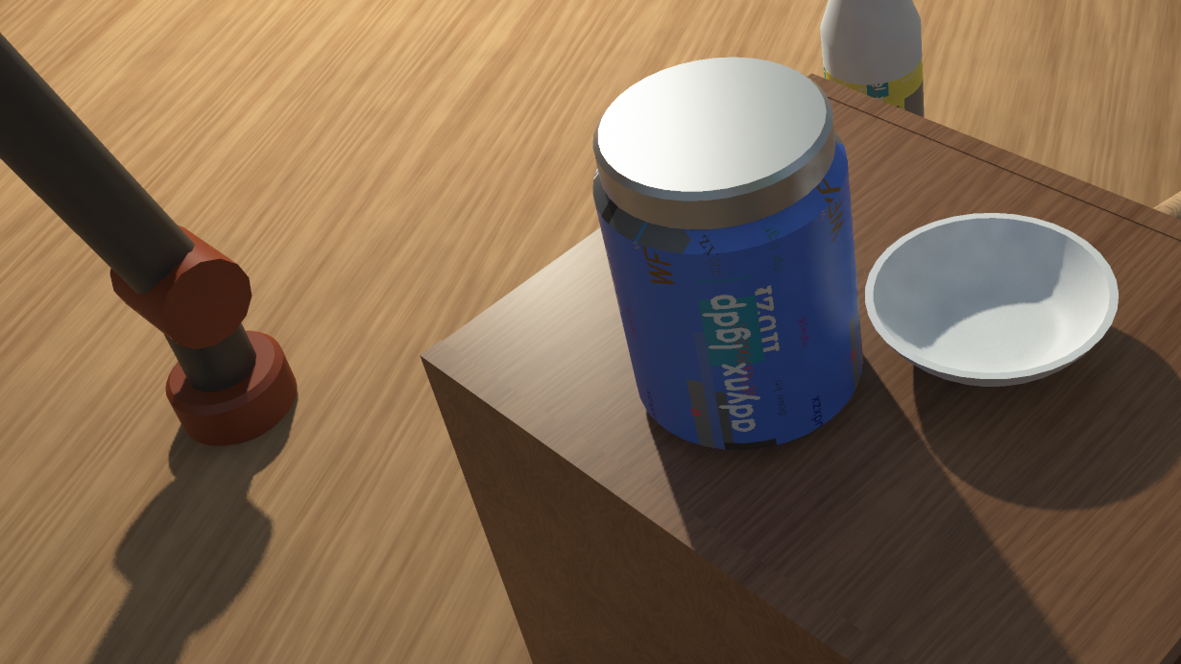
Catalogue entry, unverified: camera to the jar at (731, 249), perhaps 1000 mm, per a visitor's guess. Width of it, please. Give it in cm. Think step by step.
Distance from the camera ≈ 45.6 cm
Opposite edges: (612, 281), (852, 226)
Size in pixels = √((852 - 612)² + (281 - 226)²) = 246 px
Focal length ≈ 1410 px
Real size = distance from the camera · size in pixels / focal length = 45.6 · 246 / 1410 = 8.0 cm
